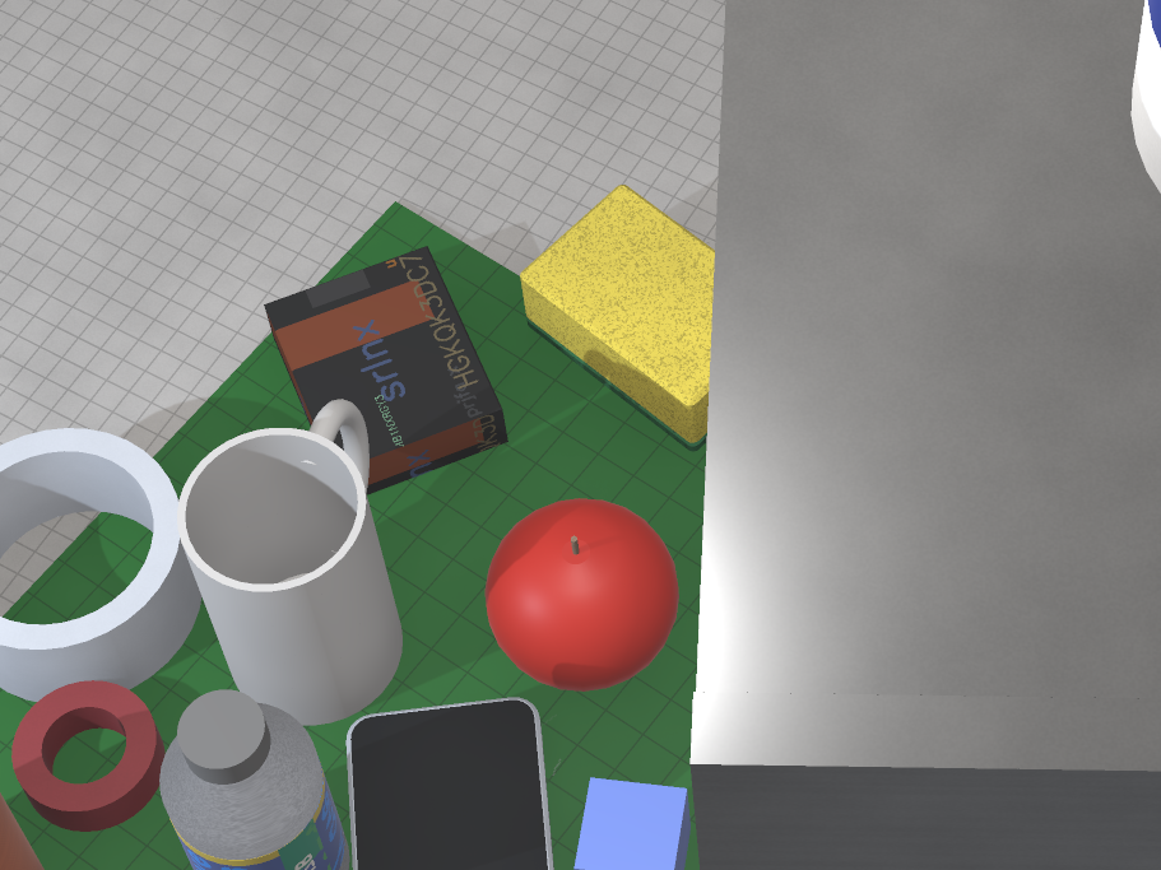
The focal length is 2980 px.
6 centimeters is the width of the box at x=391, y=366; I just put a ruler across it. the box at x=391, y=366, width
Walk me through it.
Physical span ≈ 6.0 cm (given)
Answer: 6.0 cm
